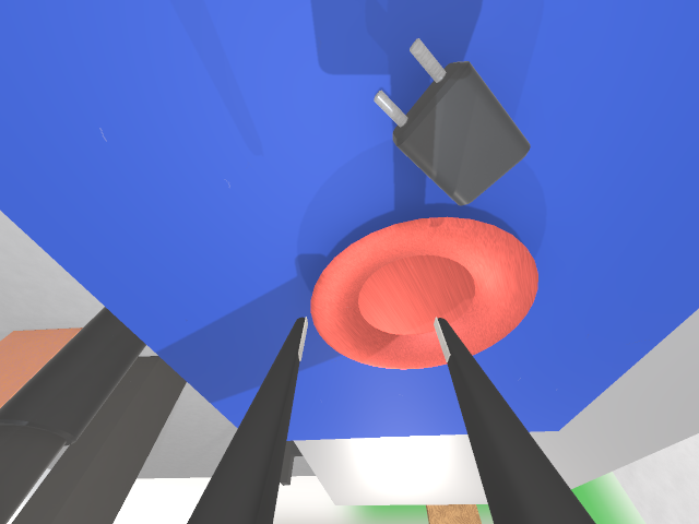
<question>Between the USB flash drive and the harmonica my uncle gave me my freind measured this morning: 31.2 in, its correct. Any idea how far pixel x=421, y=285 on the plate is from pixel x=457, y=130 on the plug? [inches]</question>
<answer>approx 3.9 in</answer>
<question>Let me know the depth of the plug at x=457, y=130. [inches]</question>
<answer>I'd say 3.7 in.</answer>
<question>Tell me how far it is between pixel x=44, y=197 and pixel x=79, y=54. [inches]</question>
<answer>It's about 3.3 in.</answer>
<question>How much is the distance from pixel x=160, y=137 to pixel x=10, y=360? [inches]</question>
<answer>83.8 in</answer>
